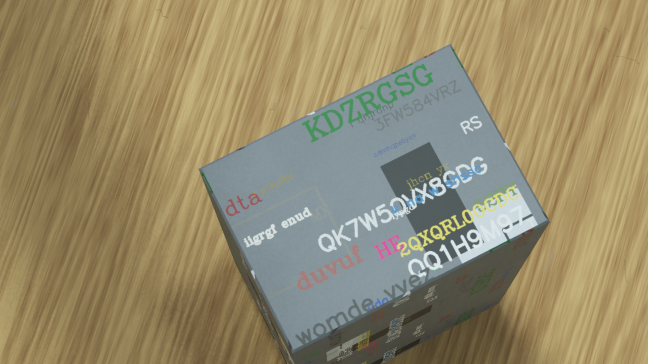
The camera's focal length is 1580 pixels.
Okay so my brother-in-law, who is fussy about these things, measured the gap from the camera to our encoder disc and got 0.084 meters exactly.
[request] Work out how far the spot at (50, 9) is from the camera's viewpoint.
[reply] 0.693 meters.
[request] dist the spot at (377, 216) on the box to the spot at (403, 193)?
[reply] 0.011 meters.
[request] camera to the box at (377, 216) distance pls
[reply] 0.496 meters.
